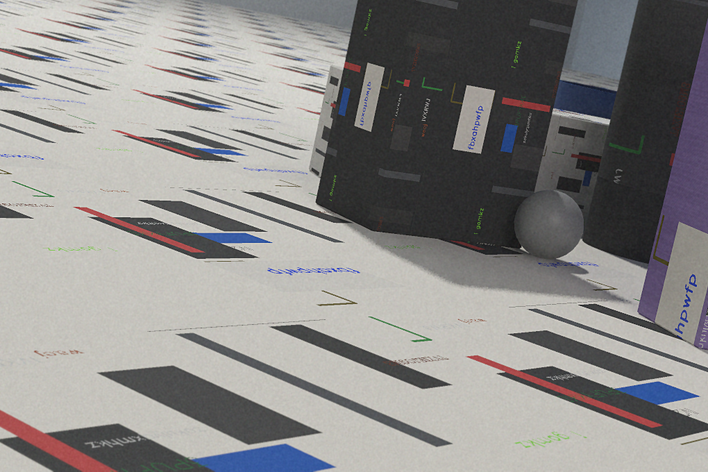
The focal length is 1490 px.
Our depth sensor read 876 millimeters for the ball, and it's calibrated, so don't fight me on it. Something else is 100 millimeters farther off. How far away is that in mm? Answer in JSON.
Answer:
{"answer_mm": 976}
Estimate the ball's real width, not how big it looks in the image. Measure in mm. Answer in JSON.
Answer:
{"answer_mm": 40}
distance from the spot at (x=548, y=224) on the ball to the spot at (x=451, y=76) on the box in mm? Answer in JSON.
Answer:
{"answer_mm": 104}
